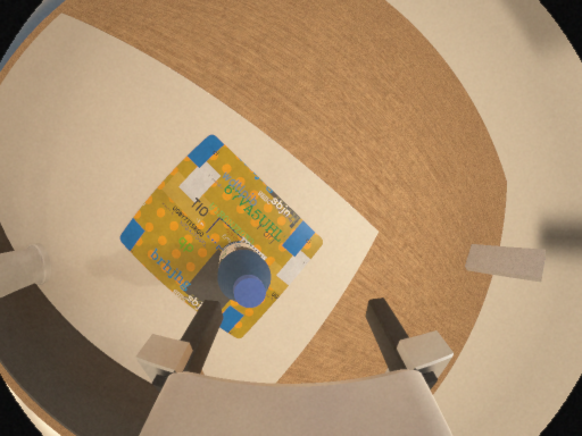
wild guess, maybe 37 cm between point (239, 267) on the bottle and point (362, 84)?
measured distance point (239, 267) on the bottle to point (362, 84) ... 193.6 cm
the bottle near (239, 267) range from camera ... 20.5 cm
